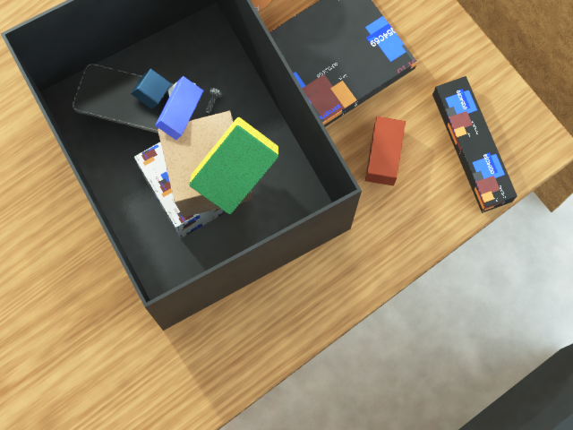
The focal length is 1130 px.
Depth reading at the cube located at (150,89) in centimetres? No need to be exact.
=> Roughly 151 centimeters from the viewpoint.
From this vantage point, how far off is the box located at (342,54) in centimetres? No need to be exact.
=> Its depth is about 163 centimeters.
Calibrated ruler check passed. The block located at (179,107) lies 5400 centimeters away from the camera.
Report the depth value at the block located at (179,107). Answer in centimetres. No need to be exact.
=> That 5400 centimeters doesn't fit this picture. I'd estimate 146 centimeters.
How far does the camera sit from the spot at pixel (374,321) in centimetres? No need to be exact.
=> About 241 centimeters from the camera.
